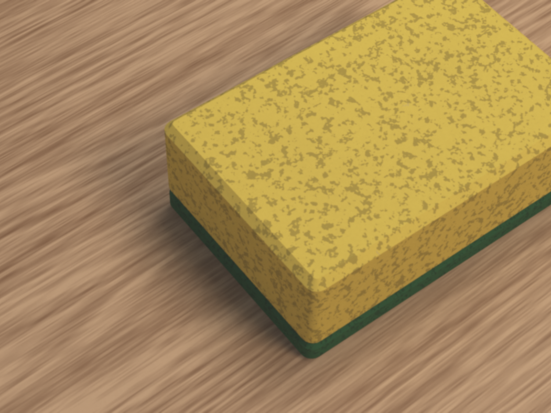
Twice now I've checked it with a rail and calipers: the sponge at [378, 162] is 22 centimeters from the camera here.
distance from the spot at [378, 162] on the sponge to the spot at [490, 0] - 7.2 centimeters
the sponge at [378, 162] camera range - 22 centimeters
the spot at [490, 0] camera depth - 27.6 centimeters
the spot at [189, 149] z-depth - 22.2 centimeters
